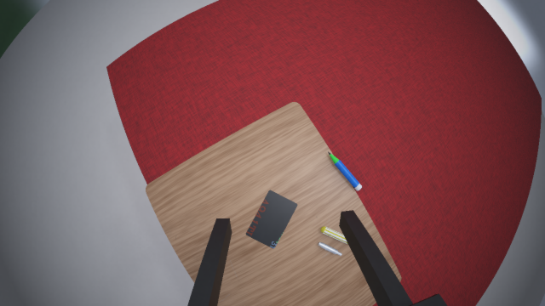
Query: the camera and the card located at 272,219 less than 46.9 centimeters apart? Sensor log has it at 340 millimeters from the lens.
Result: Yep.
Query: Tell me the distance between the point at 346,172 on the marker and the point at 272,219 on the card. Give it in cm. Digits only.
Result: 14.9
